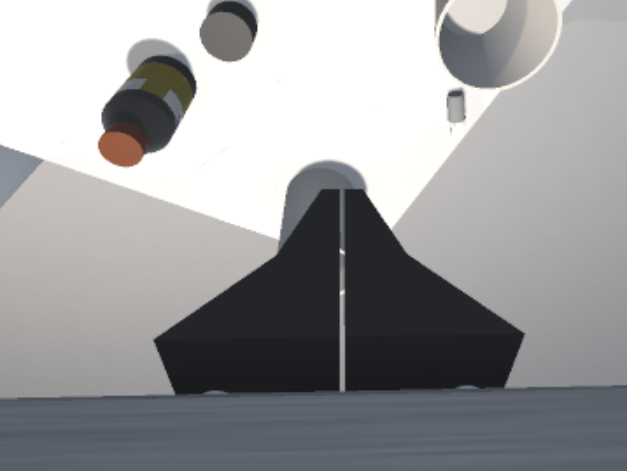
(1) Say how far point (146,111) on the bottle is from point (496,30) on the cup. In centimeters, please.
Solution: 28.1 centimetres
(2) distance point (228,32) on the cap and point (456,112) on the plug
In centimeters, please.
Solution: 20.8 centimetres
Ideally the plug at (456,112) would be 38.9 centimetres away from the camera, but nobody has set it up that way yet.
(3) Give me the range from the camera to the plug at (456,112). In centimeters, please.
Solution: 39.6 centimetres
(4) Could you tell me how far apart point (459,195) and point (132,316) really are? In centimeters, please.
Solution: 136.8 centimetres
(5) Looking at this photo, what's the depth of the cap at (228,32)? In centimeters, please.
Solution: 34.3 centimetres
